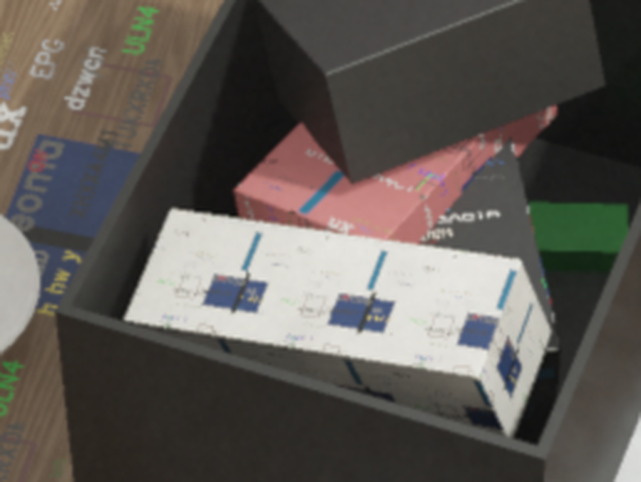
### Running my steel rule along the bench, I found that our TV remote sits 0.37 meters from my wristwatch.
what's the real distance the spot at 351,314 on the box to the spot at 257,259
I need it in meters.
0.07

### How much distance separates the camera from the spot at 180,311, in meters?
1.81

